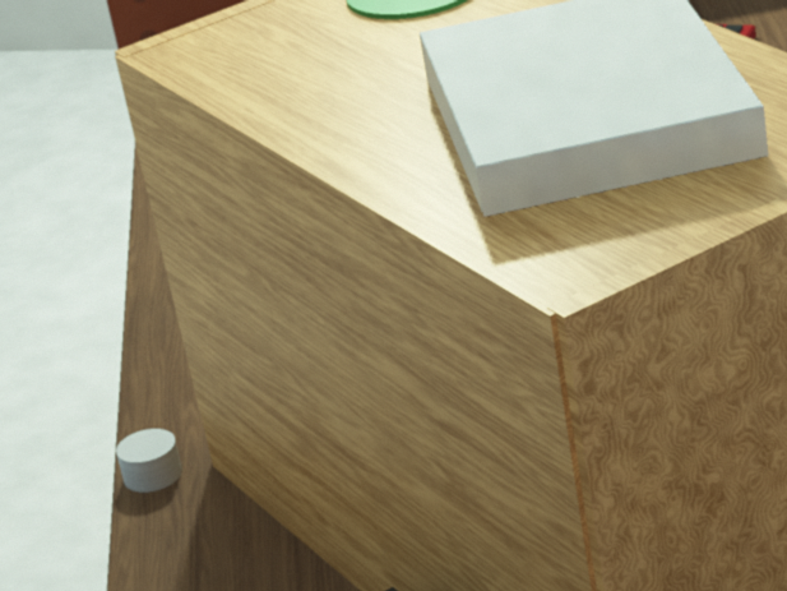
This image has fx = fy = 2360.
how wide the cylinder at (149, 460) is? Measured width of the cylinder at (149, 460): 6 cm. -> 6 cm.
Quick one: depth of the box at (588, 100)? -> 183 cm.
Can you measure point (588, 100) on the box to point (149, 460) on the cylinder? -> 74 cm.
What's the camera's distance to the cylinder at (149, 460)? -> 236 cm.
